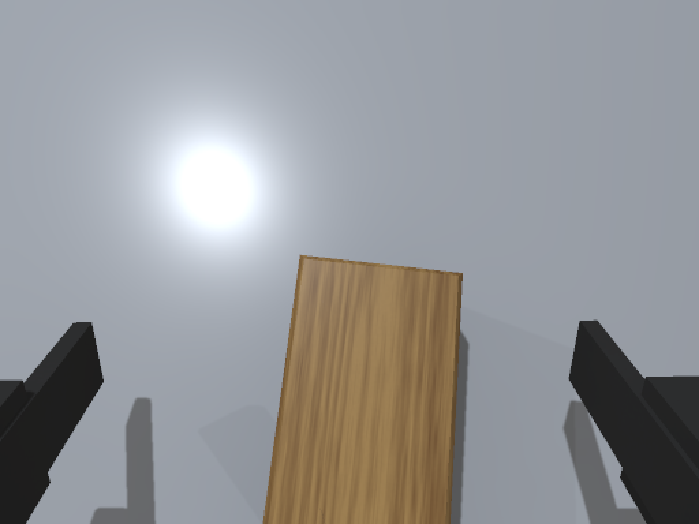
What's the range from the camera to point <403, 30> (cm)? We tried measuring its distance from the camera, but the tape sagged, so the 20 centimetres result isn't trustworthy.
About 19.2 centimetres.
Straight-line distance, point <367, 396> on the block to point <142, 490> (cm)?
About 6.6 centimetres apart.
